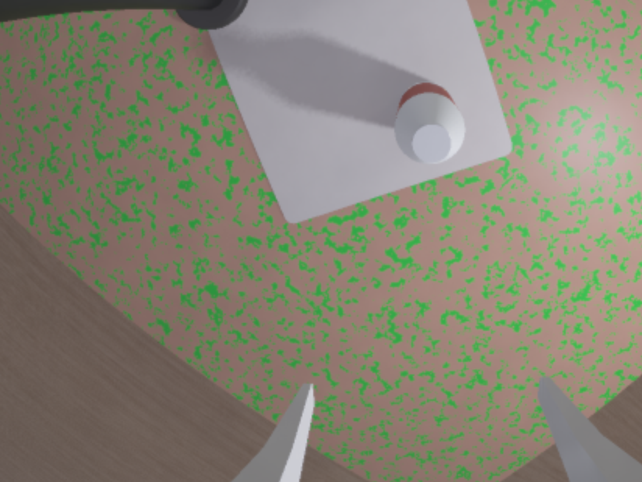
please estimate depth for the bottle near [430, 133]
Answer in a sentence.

The distance between the lens and the bottle near [430, 133] is 37.5 cm.

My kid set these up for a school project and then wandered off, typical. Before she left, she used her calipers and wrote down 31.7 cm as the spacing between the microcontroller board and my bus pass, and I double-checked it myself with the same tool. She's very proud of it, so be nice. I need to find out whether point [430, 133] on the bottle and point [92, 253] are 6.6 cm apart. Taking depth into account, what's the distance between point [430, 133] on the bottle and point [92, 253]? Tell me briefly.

Straight-line distance, point [430, 133] on the bottle to point [92, 253]: 54.1 cm.

